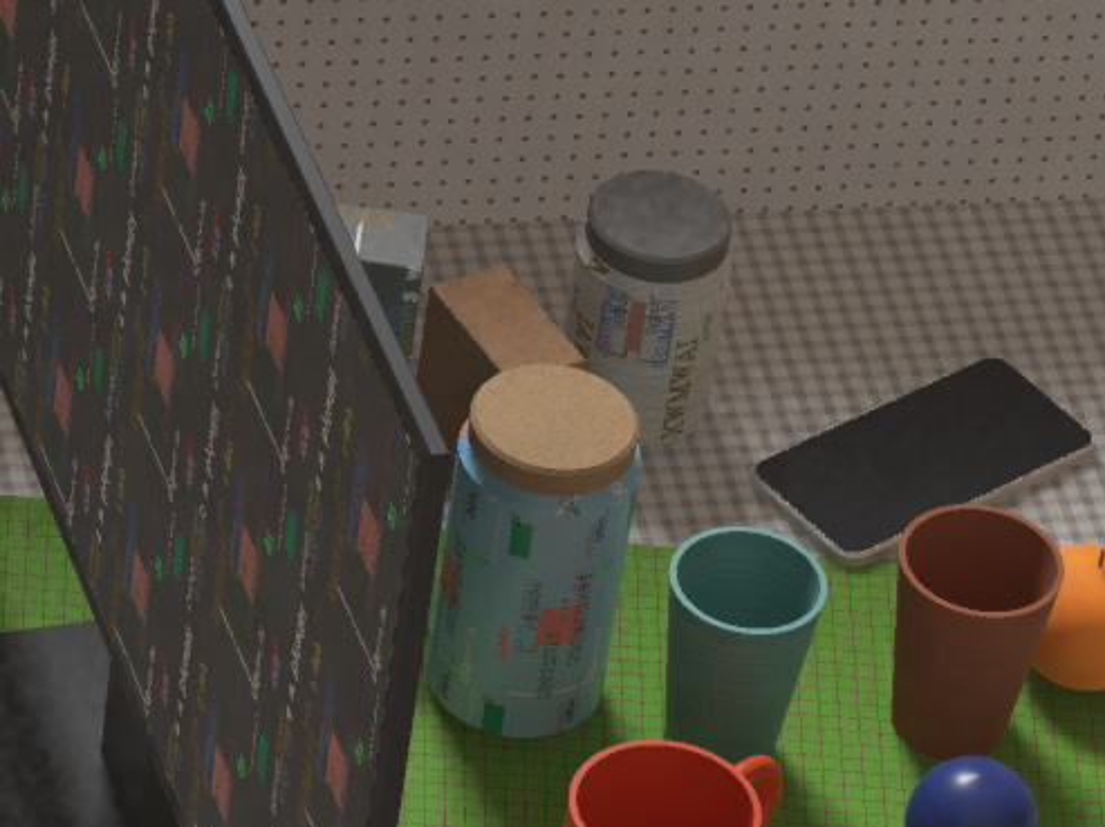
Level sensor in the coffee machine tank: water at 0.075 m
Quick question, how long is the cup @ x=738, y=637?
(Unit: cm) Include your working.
Depth ≈ 317.9 cm
Edge pixels: (693, 744), (764, 532)
Apparent size = √((764 − 693)² + (744 − 532)²) = 224 px
Focal length ≈ 7500 px
Physical size = depth × apparent size ÷ focal length = 317.9 × 224 ÷ 7500 = 9.5 cm
